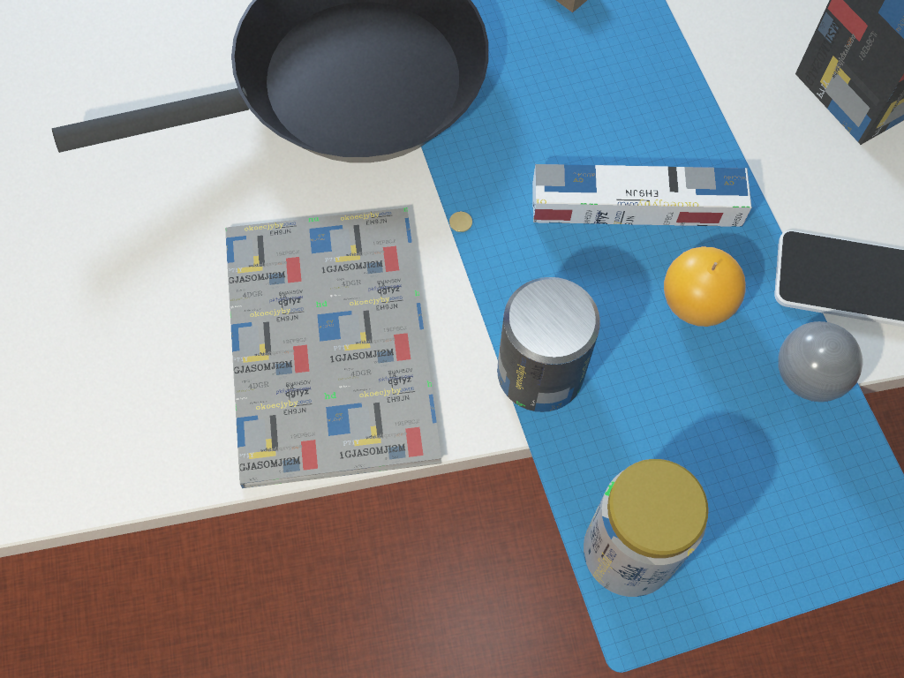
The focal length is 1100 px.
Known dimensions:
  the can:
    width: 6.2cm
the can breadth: 6.2cm
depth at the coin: 89cm
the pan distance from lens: 94.6cm
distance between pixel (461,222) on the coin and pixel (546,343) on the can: 18.8cm
